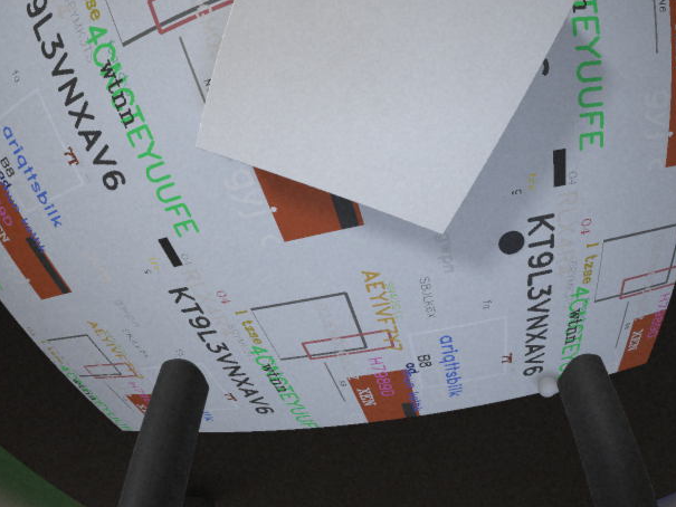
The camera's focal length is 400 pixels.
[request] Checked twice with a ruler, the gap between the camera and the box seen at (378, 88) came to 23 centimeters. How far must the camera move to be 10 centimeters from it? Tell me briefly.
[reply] That comes to 13 centimeters.
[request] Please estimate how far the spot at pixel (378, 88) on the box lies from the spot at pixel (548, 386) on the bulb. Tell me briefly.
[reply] It comes to 43.4 centimeters.
